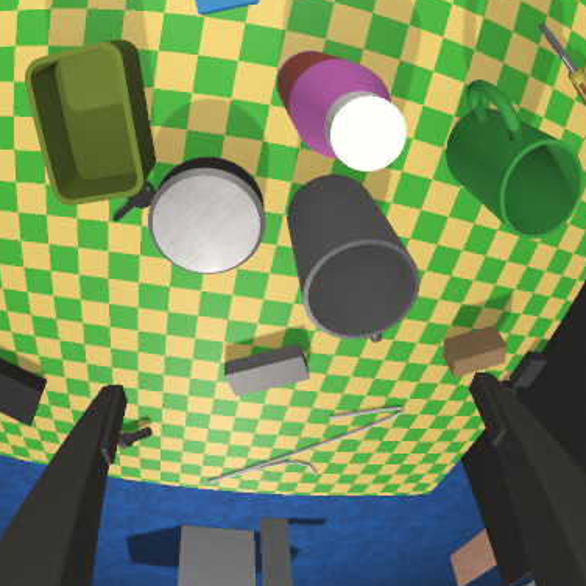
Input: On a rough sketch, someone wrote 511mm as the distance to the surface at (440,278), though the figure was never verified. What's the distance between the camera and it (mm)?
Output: Approx. 385mm.
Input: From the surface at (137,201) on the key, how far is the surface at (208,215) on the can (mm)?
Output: Approx. 66mm.
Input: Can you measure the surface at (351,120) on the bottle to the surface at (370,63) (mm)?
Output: Approx. 161mm.
